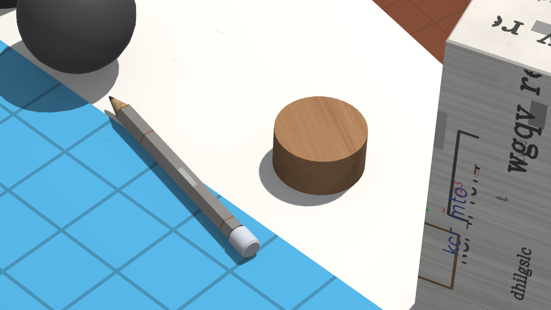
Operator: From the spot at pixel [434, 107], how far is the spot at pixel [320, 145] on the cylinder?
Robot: Somewhere around 7.9 cm.
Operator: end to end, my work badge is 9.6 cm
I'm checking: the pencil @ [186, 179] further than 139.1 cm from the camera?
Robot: no
